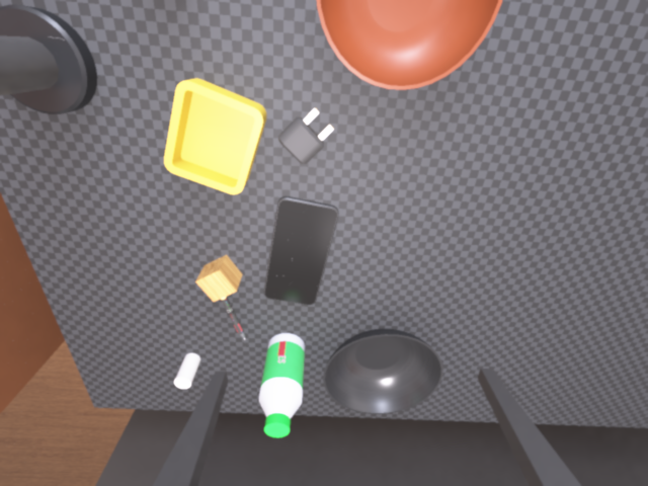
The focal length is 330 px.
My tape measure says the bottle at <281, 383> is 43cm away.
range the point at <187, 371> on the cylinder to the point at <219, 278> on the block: 19cm
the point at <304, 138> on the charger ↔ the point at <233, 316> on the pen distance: 27cm
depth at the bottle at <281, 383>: 43cm
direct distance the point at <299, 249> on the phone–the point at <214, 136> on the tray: 16cm
